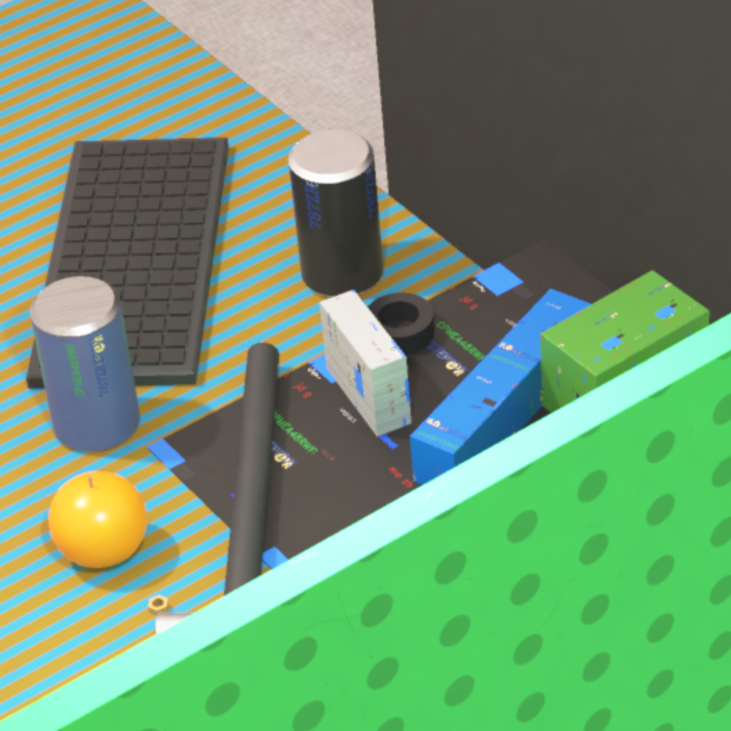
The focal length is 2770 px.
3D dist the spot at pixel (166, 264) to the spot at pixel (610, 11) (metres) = 0.51
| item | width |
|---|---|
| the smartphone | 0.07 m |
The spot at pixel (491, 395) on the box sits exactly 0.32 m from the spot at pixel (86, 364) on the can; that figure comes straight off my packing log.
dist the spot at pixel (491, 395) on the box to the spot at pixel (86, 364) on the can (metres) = 0.32
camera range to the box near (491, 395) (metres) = 2.2
